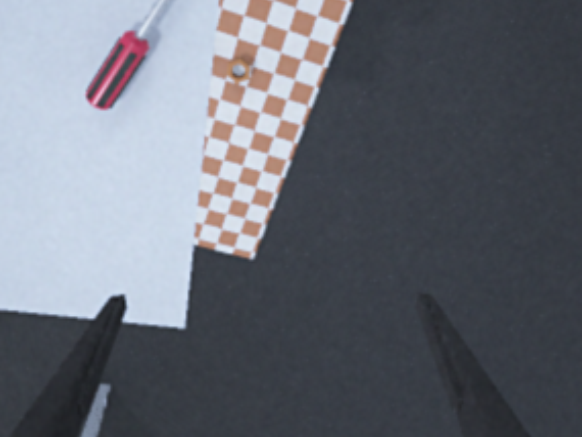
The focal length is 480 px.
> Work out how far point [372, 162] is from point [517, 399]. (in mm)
I'd say 1144 millimetres.
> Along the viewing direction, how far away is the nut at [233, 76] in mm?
It's about 408 millimetres away.
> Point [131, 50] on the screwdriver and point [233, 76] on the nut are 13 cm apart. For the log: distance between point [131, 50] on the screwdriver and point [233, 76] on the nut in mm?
That's given as 130 millimetres.
